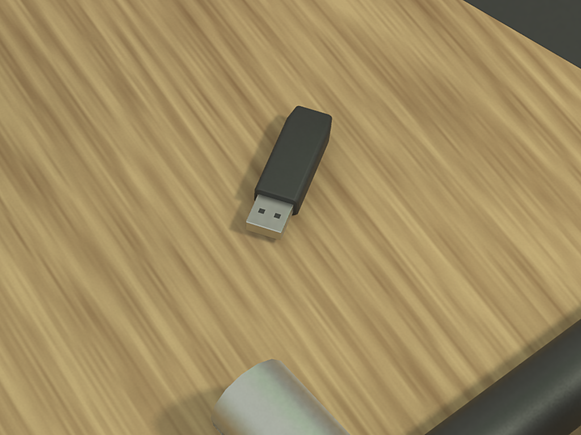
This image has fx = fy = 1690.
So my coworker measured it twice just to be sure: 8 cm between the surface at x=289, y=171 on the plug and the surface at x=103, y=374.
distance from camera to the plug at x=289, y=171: 47.9 cm.
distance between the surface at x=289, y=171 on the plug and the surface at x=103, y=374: 8 cm.
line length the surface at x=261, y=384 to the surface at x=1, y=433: 7 cm.
